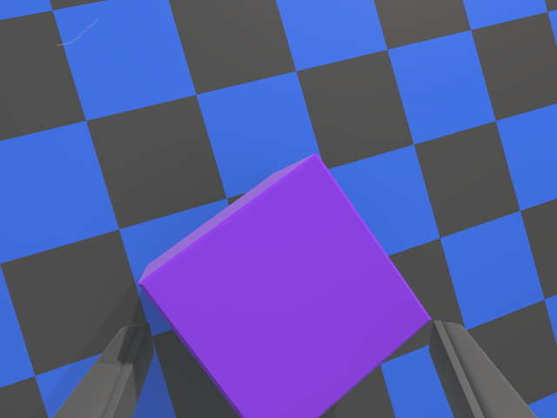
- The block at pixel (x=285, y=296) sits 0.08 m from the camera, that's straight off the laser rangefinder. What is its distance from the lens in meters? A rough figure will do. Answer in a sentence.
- The camera is separated from the block at pixel (x=285, y=296) by 0.08 m.
